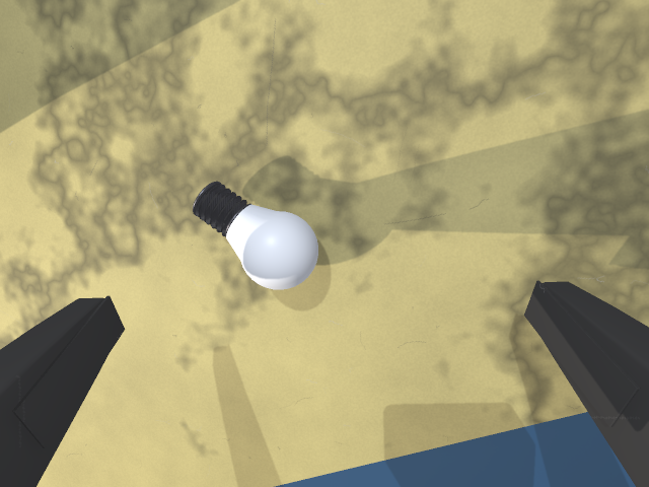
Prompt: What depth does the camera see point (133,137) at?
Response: About 4.9 in

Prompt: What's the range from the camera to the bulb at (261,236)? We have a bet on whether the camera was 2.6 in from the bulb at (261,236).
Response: About 3.8 in

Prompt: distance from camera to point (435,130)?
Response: About 4.1 in

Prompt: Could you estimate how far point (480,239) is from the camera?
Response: About 4.2 in

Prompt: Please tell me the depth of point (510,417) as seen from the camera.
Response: About 4.6 in

